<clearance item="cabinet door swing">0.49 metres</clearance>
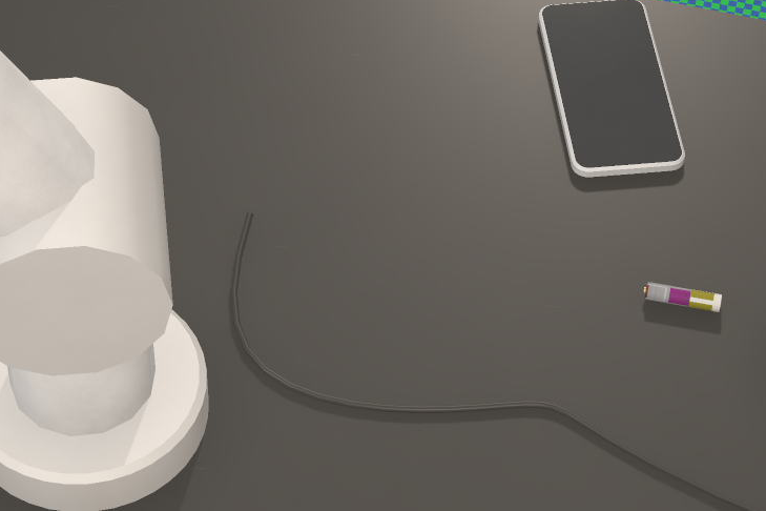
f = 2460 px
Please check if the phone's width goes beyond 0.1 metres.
no
